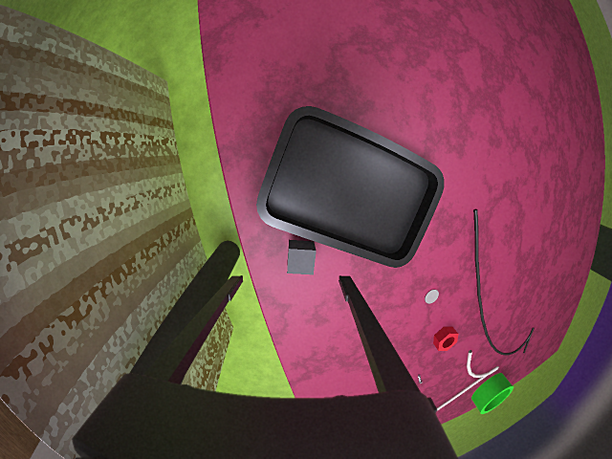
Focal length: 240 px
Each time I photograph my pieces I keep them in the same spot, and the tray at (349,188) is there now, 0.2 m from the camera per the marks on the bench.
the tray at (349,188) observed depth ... 0.2 m
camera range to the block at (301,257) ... 0.195 m
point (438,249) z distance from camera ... 0.226 m
